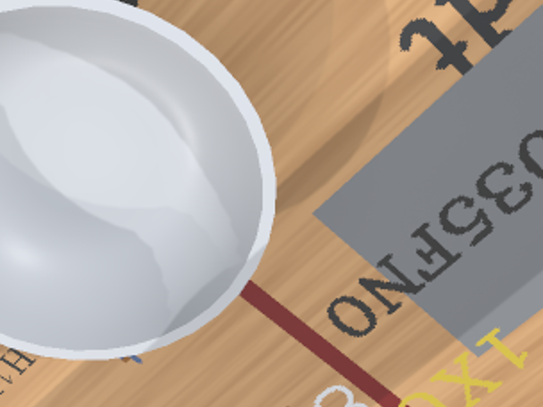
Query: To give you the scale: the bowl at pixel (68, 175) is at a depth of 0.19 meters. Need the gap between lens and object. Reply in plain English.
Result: 0.19 meters, as you mentioned.
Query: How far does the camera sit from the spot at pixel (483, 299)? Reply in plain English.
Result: That's 0.22 meters.
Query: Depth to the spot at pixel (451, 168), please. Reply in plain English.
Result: The camera is 0.2 meters from the spot at pixel (451, 168).
